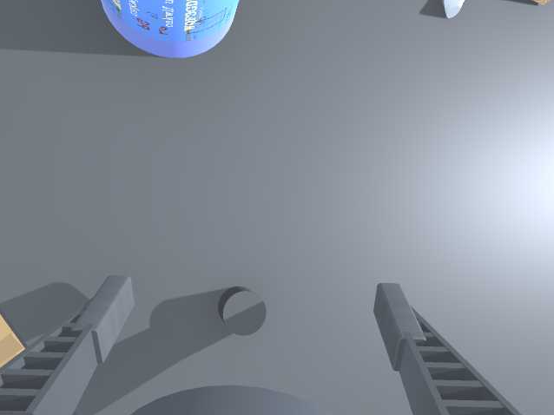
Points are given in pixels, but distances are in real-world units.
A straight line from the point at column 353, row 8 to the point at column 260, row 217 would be 0.113 meters long.
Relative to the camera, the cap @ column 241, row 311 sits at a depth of 0.157 meters.
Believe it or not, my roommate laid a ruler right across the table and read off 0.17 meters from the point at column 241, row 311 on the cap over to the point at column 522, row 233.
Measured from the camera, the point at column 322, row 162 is 0.204 meters away.
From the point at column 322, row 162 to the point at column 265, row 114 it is 0.037 meters.
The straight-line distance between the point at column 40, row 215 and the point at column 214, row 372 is 0.101 meters.
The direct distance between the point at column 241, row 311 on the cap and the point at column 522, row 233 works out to 0.17 meters.
